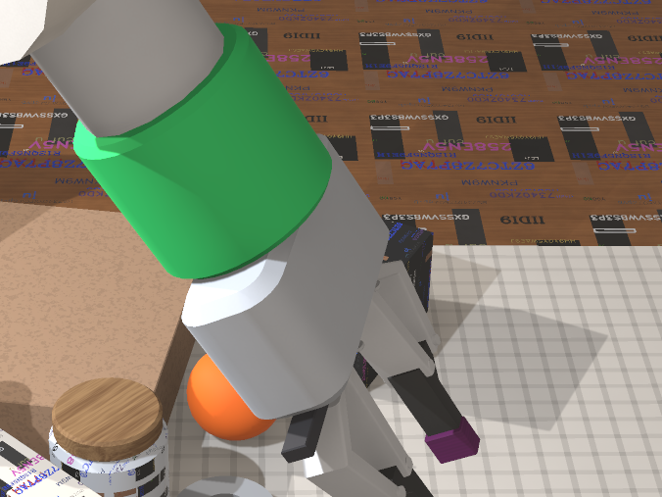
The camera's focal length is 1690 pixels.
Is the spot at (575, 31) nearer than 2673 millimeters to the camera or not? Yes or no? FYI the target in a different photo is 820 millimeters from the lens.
no
